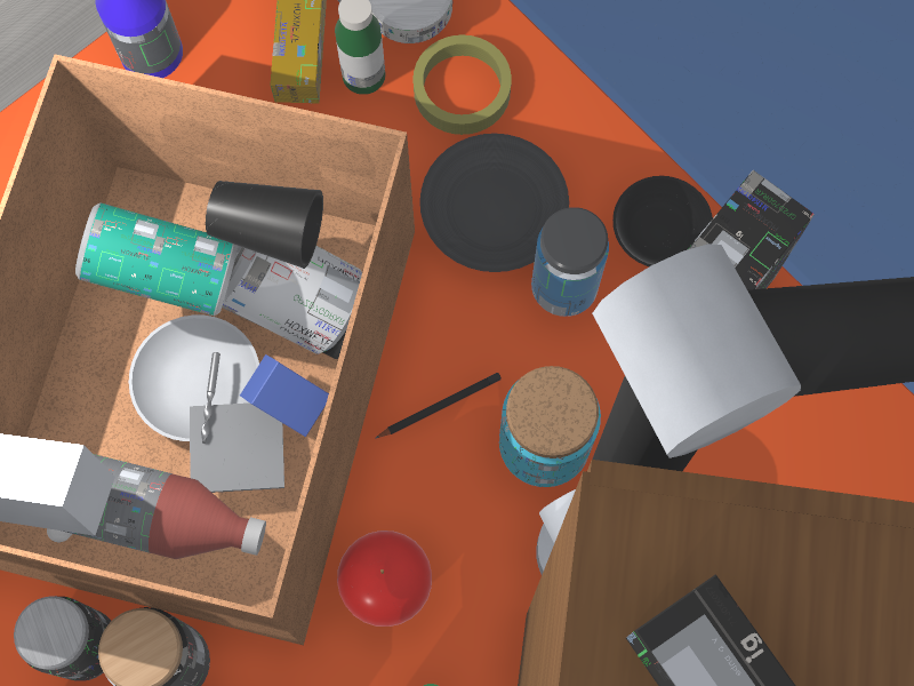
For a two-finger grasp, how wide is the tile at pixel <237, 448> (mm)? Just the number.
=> 81
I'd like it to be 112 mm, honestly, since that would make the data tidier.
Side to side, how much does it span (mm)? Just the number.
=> 81
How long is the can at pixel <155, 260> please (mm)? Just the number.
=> 120
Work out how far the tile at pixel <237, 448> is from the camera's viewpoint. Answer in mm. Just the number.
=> 1278
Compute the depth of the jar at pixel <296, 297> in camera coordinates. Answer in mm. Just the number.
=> 1251
